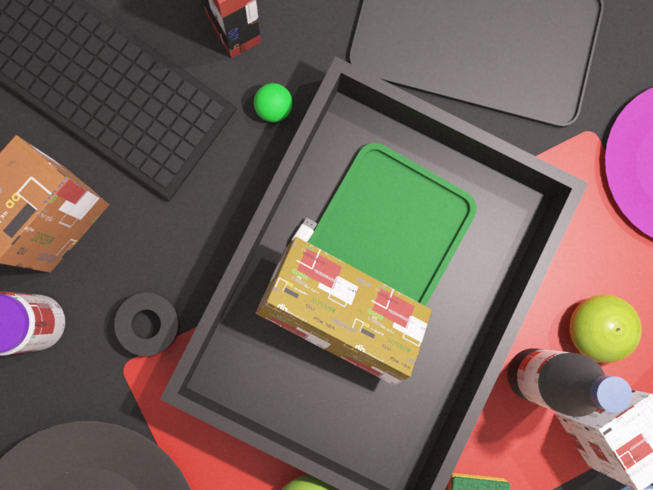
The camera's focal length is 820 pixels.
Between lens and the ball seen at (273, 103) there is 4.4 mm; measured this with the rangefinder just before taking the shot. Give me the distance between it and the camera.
It looks closer to 892 mm, so I'd double-check that 4.4 mm.

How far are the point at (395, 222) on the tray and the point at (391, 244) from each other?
26 mm

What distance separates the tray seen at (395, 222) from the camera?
922 mm

